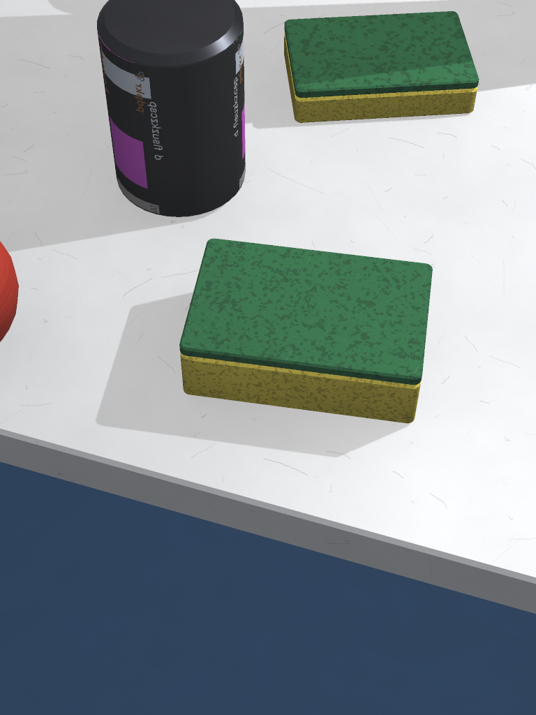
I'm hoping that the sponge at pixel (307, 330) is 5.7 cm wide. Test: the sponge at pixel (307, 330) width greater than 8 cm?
yes

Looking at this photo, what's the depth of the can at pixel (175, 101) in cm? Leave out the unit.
58.1

